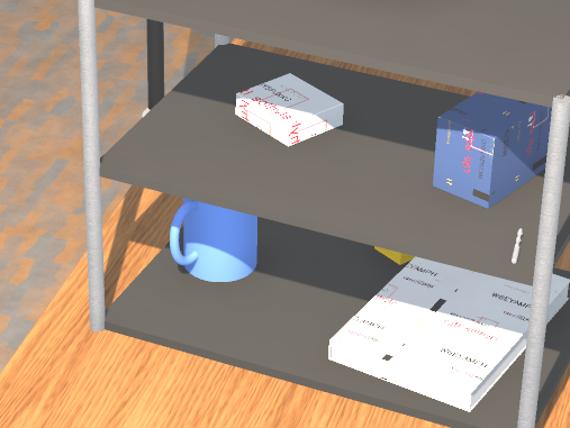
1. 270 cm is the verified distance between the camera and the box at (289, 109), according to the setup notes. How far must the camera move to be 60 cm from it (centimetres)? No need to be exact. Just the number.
210
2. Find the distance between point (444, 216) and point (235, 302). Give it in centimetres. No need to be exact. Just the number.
41
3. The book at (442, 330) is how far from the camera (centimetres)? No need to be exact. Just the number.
270
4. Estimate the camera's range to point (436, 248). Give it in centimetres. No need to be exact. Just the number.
247
